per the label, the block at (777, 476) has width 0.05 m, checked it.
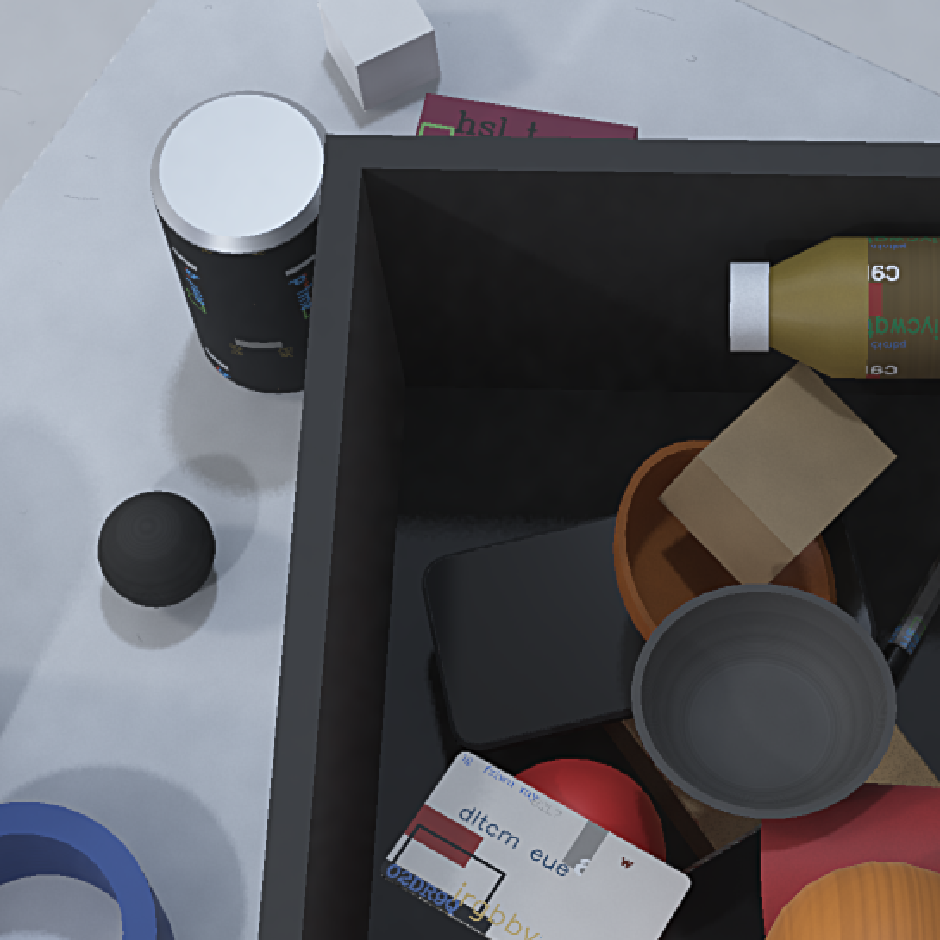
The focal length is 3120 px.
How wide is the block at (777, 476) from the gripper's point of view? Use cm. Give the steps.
True size = 5.0 cm (from the question)
Answer: 5.0 cm
